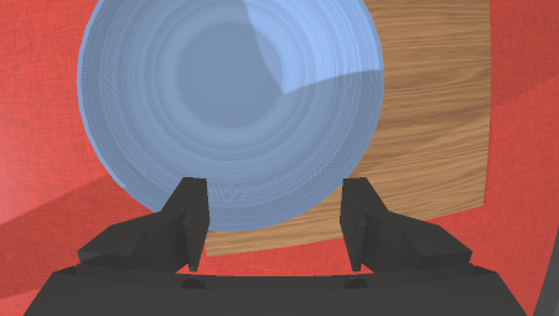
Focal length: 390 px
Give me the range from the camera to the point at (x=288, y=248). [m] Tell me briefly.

It's about 0.335 m away.

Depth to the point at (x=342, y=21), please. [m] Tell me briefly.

I'd say 0.244 m.

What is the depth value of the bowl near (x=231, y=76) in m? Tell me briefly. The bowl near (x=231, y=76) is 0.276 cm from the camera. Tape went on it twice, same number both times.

I think there's been a mix-up: it looks like 0.276 m, not 0.276 cm.

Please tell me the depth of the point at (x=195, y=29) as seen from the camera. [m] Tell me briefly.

Close to 0.261 m.

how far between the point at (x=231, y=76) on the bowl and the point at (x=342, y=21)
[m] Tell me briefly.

About 0.089 m apart.

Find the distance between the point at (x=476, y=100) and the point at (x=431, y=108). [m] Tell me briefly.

Estimated: 0.048 m.

